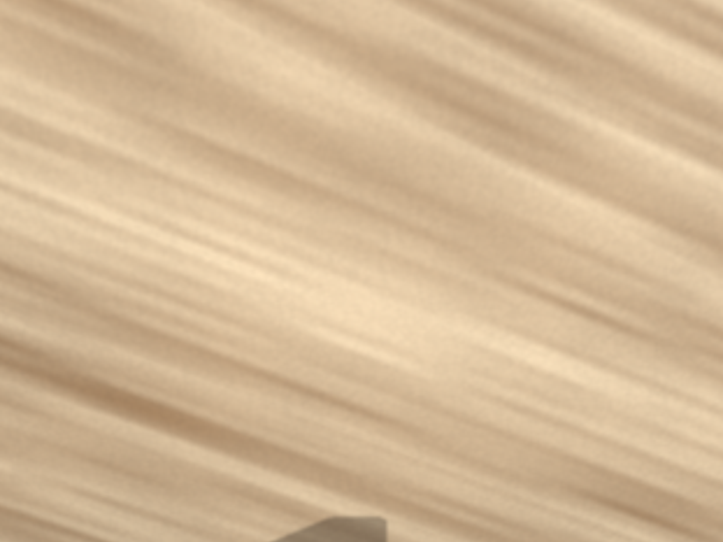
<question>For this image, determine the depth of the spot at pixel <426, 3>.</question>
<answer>about 9.8 centimeters</answer>
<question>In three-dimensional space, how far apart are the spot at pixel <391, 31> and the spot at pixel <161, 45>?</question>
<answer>about 2.1 centimeters</answer>
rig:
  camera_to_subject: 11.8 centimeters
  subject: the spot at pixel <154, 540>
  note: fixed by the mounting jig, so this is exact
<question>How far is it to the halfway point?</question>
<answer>5.9 centimeters</answer>
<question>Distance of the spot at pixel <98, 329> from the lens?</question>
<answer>about 10.9 centimeters</answer>
